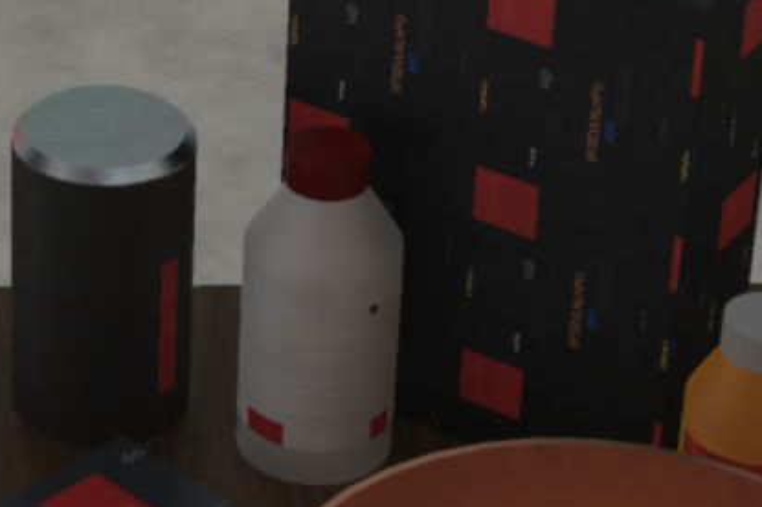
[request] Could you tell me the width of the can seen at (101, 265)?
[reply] 0.06 m
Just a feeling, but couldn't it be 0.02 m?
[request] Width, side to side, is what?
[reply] 0.06 m
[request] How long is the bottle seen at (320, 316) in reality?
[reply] 0.13 m
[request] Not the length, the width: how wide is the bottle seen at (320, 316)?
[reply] 0.06 m
